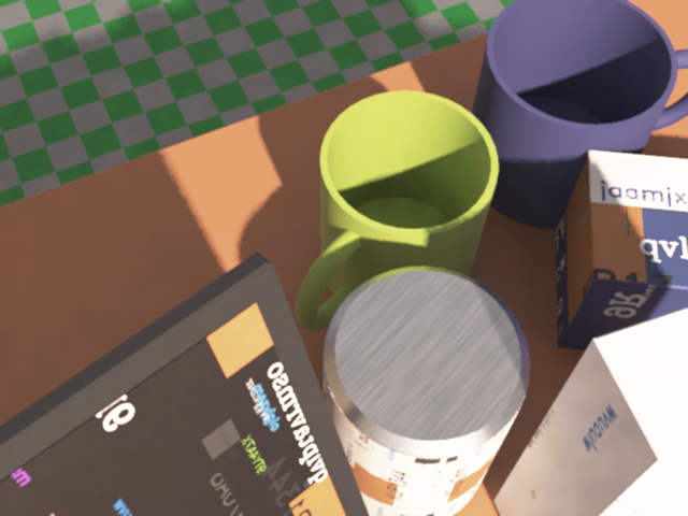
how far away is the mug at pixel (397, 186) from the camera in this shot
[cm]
Approximately 46.7 cm.
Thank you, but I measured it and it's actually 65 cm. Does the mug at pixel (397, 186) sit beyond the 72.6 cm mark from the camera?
No
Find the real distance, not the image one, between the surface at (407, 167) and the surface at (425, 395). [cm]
I get 23.9 cm.
